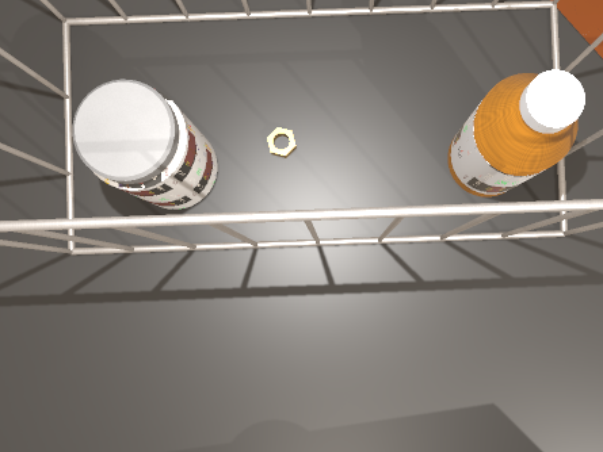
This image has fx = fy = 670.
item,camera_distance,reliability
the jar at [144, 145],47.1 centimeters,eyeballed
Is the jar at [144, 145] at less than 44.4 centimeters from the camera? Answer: yes
